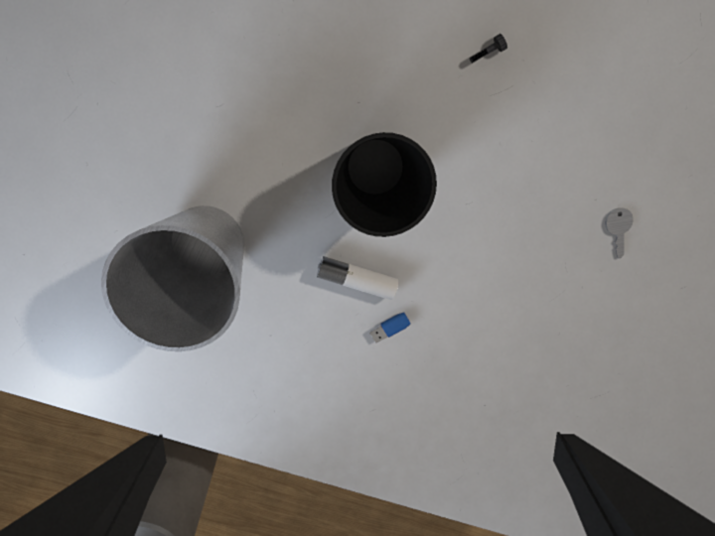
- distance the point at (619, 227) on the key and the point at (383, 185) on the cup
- Roughly 0.198 metres
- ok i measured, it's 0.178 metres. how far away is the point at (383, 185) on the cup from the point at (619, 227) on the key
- 0.178 metres
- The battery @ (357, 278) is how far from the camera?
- Roughly 0.399 metres
